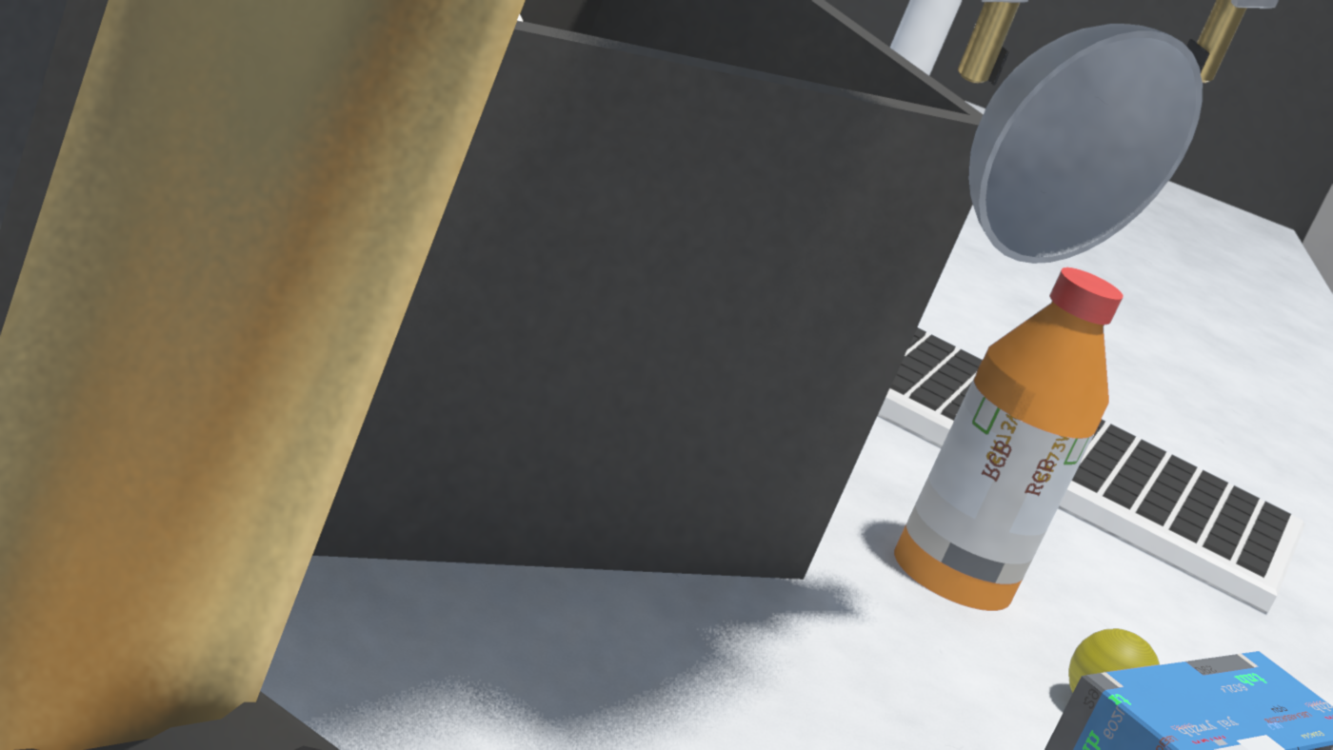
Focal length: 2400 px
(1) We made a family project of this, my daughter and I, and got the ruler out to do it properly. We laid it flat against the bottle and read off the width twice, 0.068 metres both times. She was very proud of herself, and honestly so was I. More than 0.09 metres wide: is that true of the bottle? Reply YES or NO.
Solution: NO
